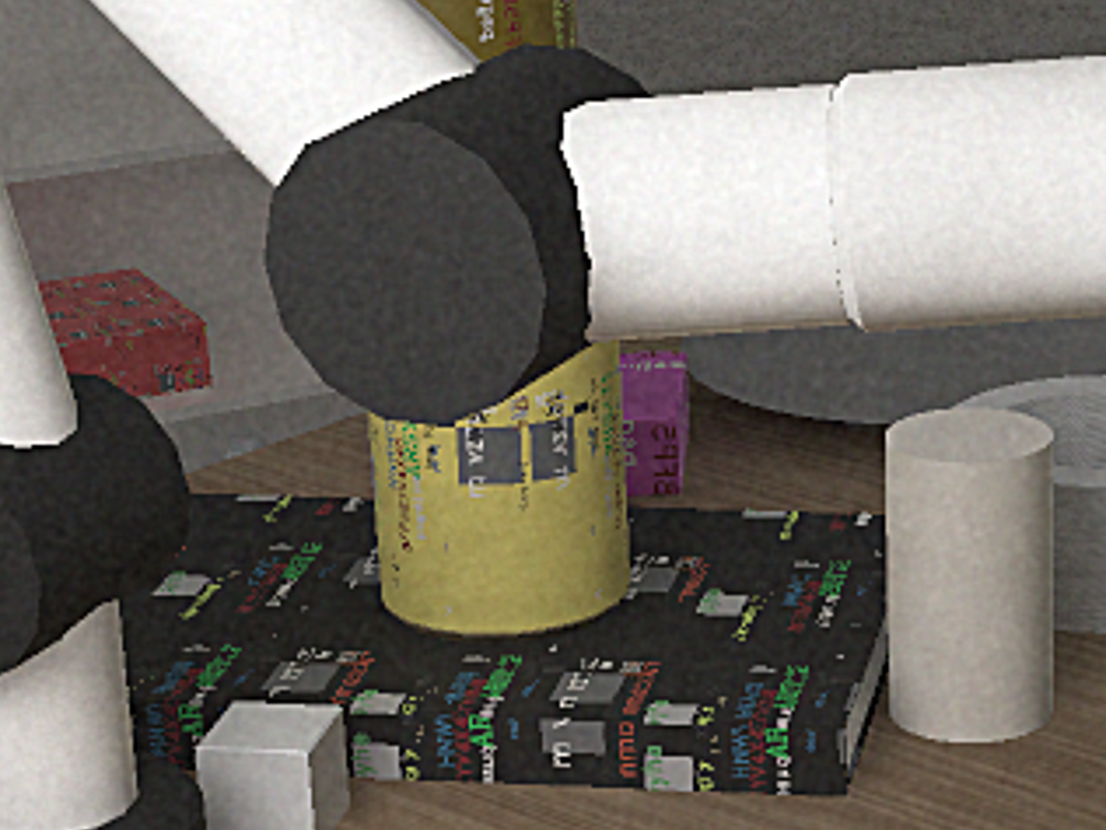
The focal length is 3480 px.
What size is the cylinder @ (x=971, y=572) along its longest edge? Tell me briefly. Estimated 9.5 centimetres.
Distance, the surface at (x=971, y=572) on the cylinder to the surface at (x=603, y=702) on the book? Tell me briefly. Looks like 10.9 centimetres.
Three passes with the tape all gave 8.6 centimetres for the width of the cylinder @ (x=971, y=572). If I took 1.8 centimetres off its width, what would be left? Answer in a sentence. Going by the figure you gave, it's 6.8 centimetres.
